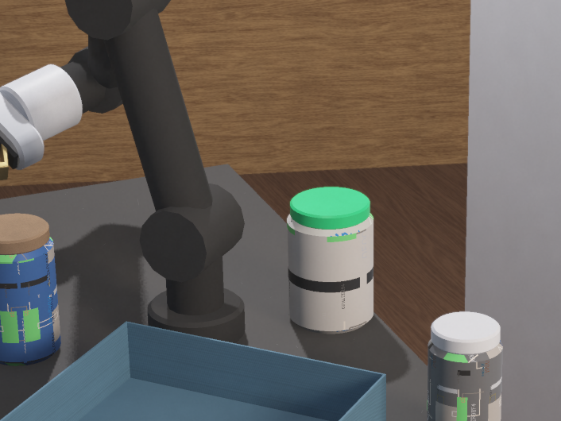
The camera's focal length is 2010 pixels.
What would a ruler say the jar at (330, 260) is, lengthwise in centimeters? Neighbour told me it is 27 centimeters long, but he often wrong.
15 centimeters, roughly.
